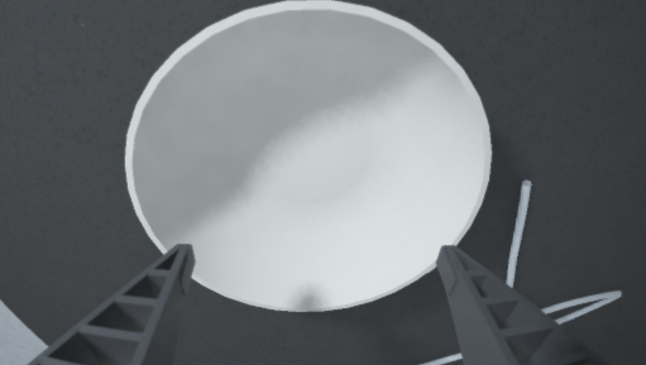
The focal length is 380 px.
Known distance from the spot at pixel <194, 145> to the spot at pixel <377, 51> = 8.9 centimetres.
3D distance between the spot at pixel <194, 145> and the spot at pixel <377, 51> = 8.9 centimetres.
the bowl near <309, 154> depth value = 17.7 centimetres.
